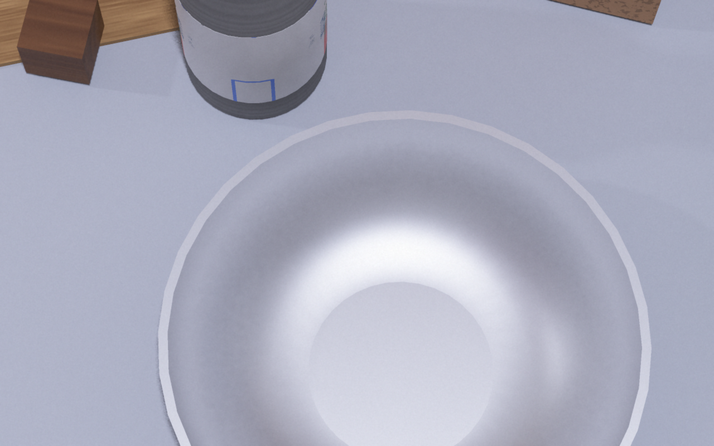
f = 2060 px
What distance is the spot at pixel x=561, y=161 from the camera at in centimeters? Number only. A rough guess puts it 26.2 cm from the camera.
72.1
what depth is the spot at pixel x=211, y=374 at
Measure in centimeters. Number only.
67.7
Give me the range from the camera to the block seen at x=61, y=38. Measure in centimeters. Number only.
70.5
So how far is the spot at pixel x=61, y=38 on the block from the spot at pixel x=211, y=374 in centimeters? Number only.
12.8
